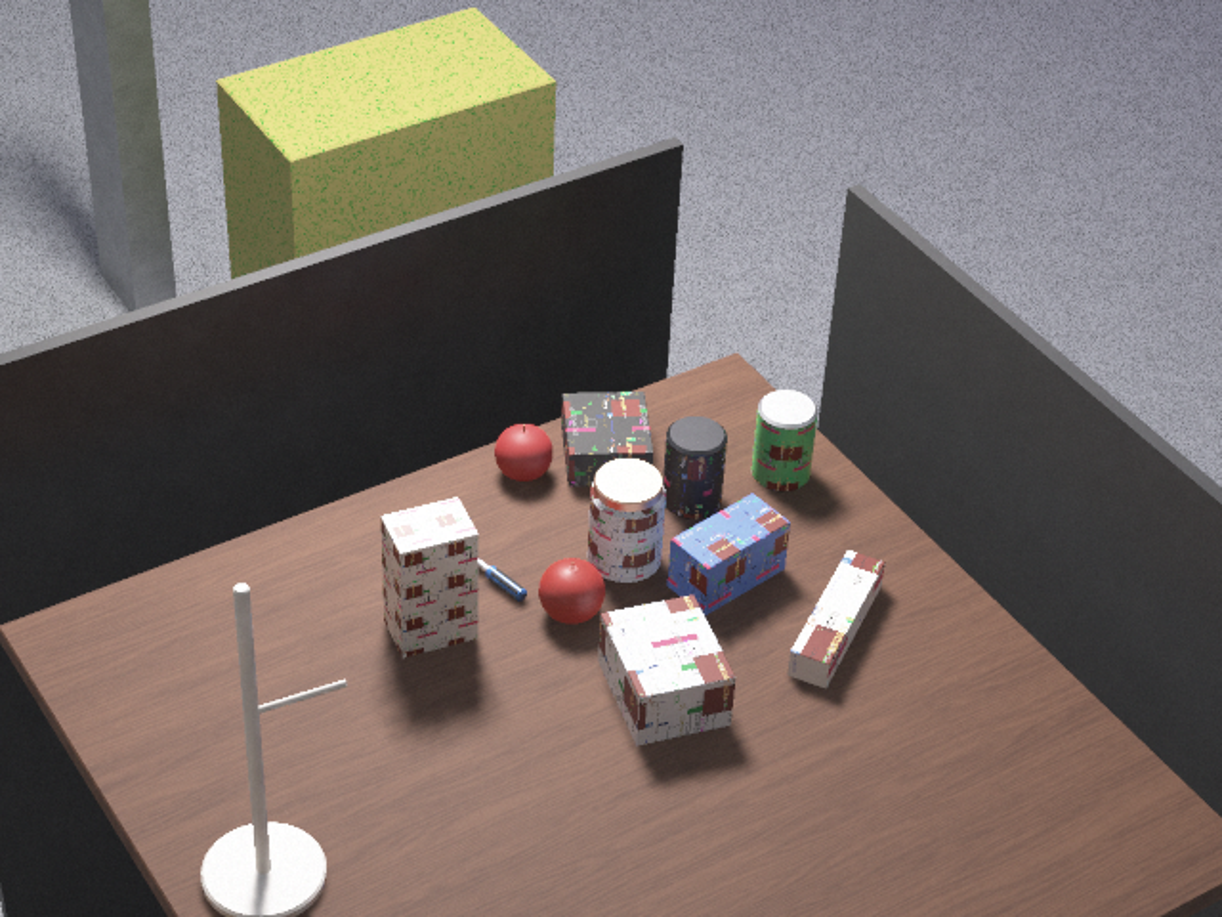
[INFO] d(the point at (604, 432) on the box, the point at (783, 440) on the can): 0.2 metres
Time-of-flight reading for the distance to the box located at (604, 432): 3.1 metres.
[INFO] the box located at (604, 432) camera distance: 3.1 metres
